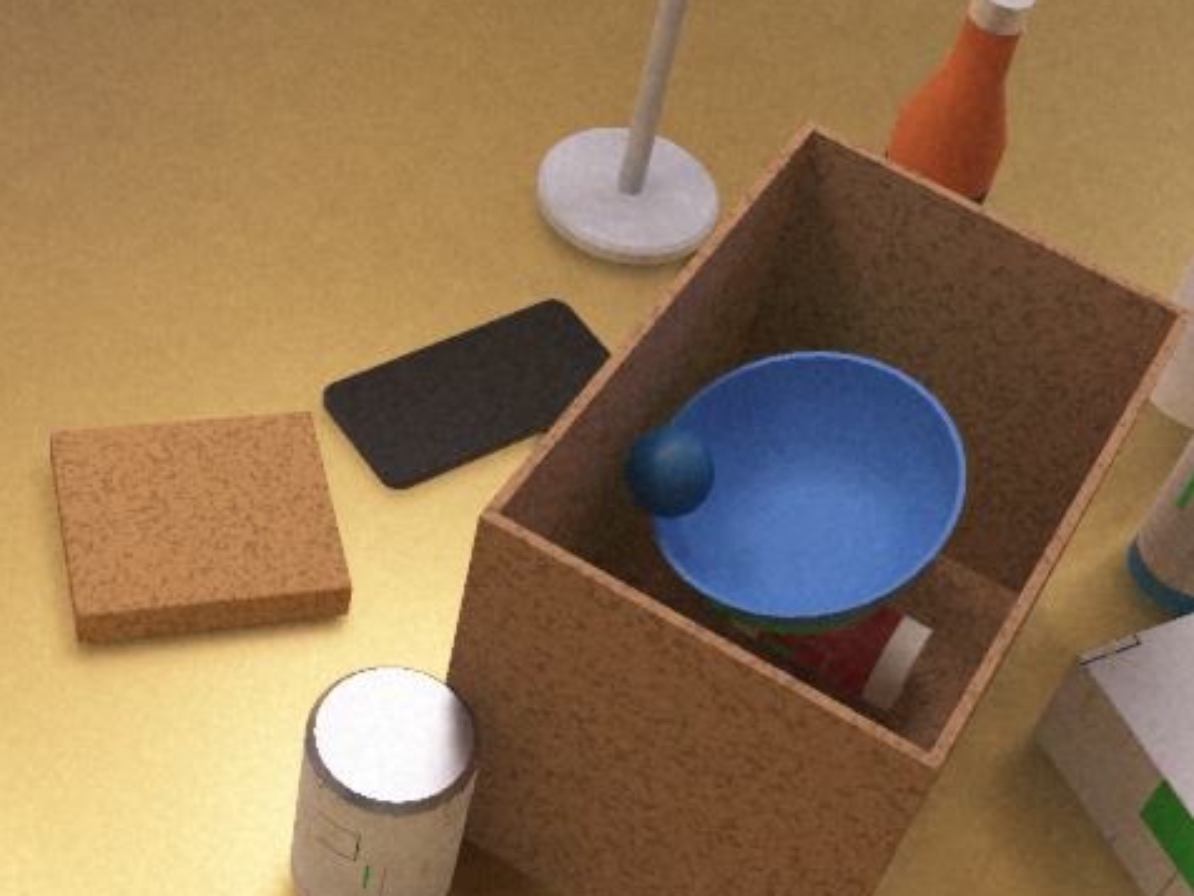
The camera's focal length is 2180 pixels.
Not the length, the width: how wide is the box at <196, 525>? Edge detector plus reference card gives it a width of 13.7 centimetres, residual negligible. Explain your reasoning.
True size ~ 13.7 cm (your figure)
There's nothing to calculate: the width is 13.7 cm.
